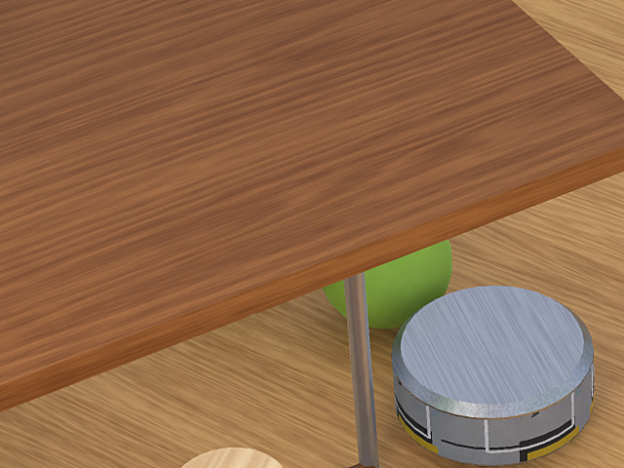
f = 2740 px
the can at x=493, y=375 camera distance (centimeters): 113.7
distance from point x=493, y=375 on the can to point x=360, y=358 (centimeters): 6.7
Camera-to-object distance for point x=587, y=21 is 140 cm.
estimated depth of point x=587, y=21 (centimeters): 140
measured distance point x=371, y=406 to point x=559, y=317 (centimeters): 9.8
